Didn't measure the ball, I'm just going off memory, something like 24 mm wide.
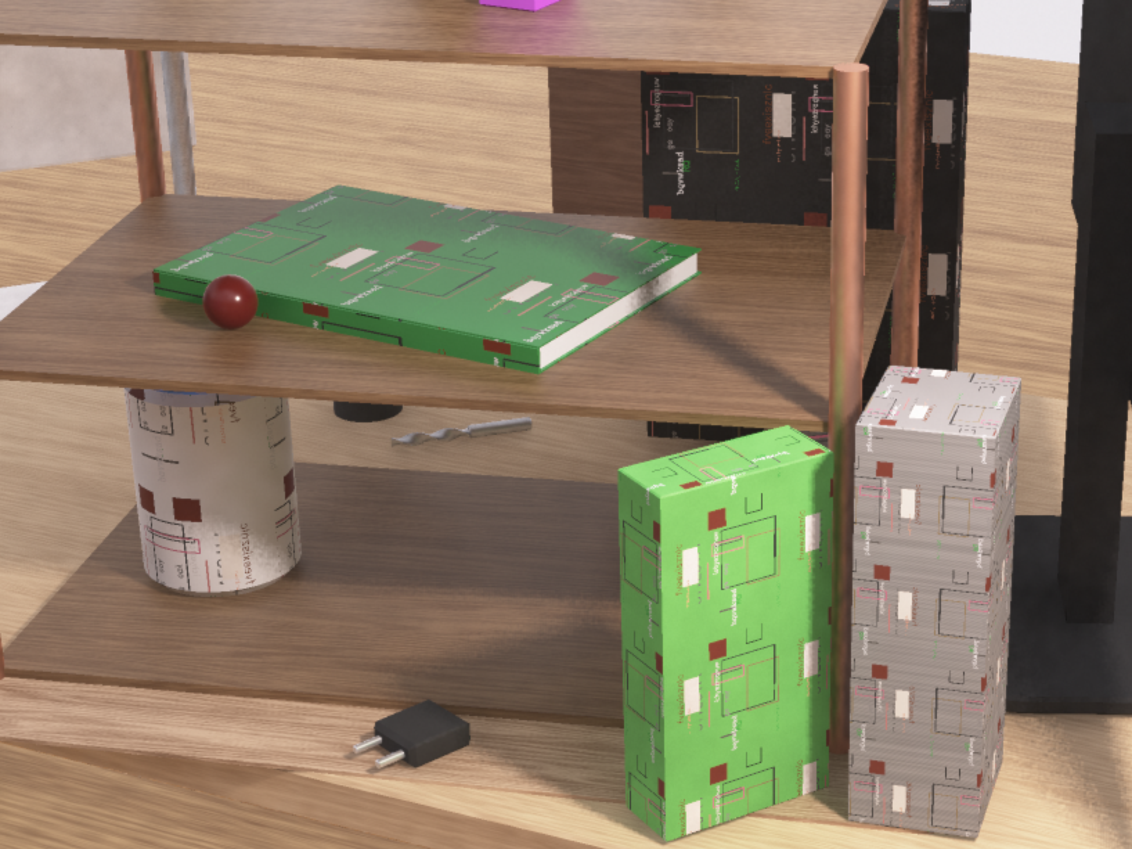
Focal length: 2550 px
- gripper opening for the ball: 27 mm.
